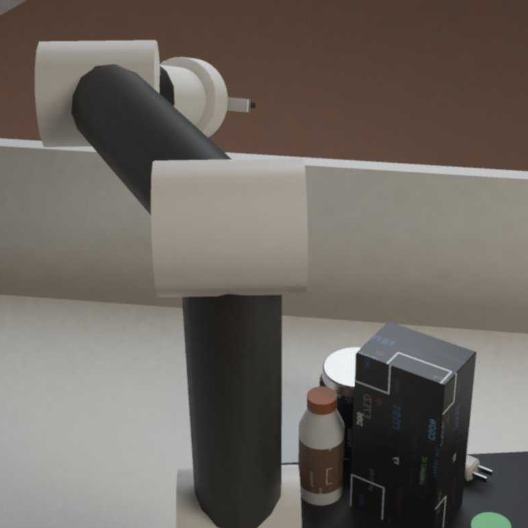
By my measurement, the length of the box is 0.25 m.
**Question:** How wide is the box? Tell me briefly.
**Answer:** 0.14 m wide.

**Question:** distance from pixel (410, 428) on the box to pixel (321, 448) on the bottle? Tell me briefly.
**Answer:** I get 0.13 m.

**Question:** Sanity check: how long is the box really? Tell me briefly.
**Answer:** The stated value is 0.25 m.

